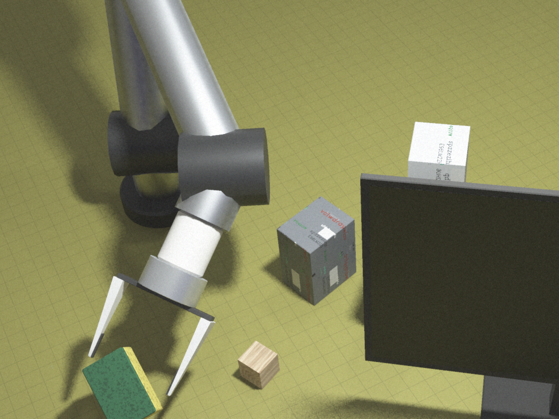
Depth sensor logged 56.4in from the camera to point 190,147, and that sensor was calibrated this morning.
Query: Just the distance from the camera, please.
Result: 56.4in.
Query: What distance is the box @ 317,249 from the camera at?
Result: Approximately 61.3in.
